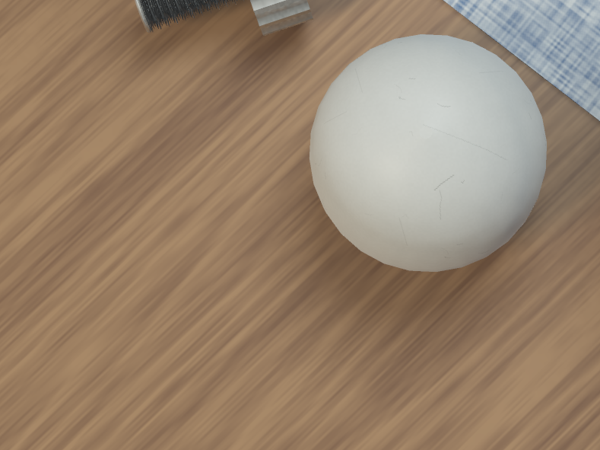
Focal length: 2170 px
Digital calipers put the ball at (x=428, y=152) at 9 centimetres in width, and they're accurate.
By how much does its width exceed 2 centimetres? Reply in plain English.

It works out to 7 centimetres.

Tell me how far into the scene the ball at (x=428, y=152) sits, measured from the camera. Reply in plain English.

The depth is 80.2 centimetres.

